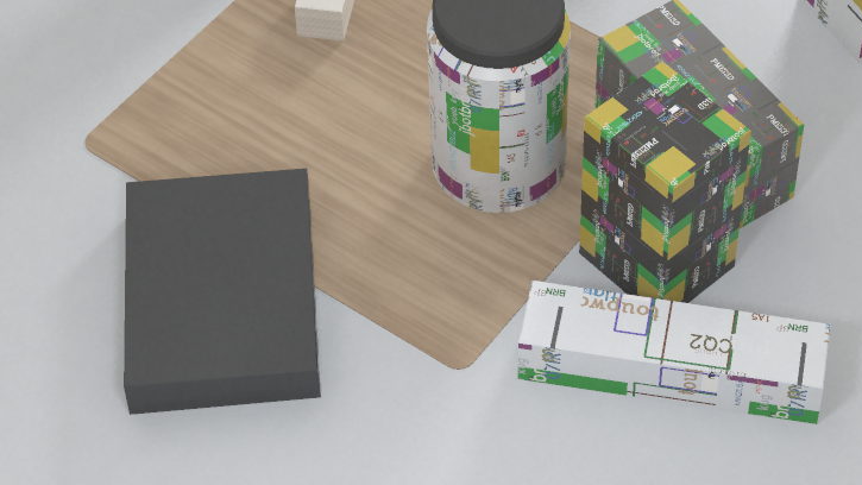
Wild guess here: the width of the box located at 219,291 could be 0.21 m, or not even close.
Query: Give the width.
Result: 0.11 m wide.
